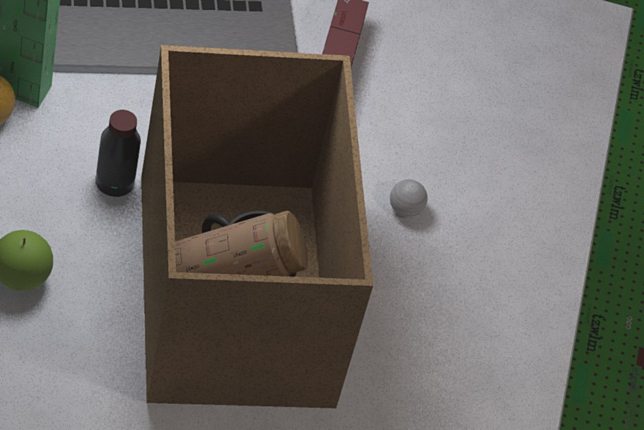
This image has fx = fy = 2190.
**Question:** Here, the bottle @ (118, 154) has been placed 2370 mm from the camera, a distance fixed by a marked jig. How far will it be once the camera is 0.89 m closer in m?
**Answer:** 1.48 m.

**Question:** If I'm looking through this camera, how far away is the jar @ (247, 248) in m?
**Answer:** Roughly 2.2 m.

